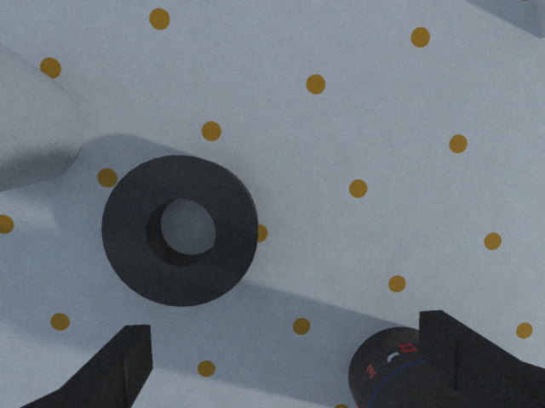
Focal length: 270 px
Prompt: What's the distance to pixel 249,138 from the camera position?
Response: 5.6 in

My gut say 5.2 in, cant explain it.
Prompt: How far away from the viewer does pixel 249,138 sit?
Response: 5.6 in

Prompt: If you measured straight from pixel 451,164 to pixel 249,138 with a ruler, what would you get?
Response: 4.3 in

